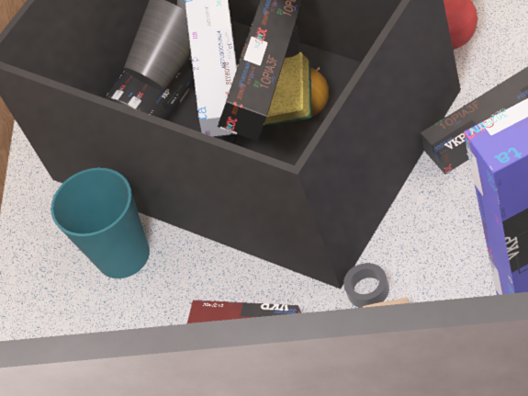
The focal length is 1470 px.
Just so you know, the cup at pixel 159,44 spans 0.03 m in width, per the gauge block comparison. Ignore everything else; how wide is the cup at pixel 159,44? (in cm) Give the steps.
Physical size ~ 3.0 cm (from the question)
No estimate is needed, so the answer is 3.0 cm.
